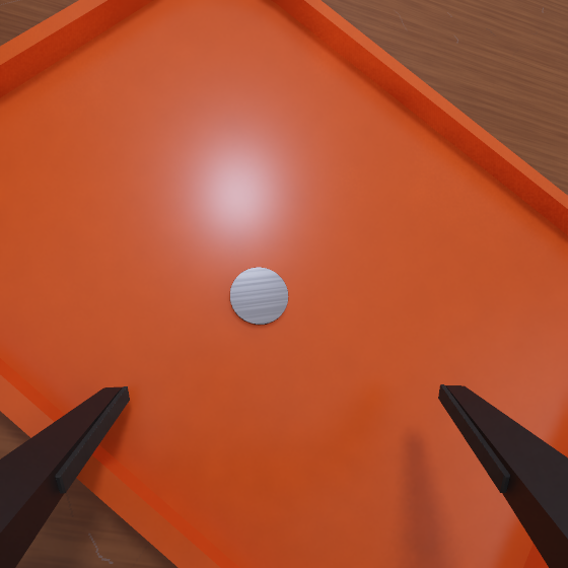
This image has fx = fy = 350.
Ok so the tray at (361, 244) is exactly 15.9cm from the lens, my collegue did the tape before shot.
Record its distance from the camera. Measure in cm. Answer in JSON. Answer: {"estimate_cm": 15.9}
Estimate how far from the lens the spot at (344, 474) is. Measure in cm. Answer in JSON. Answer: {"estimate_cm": 13.2}
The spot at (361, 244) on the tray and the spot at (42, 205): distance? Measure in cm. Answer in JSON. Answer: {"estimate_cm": 13.4}
